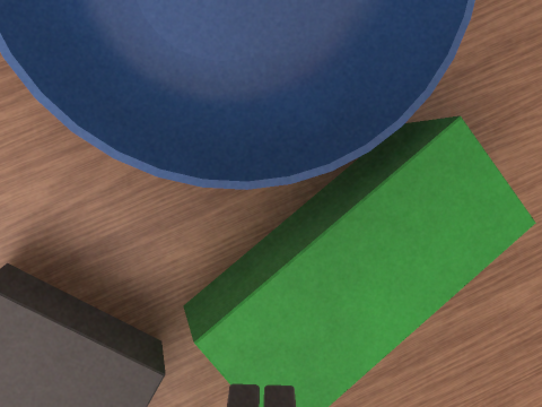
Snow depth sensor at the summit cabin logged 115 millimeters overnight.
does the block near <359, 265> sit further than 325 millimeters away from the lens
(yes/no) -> no
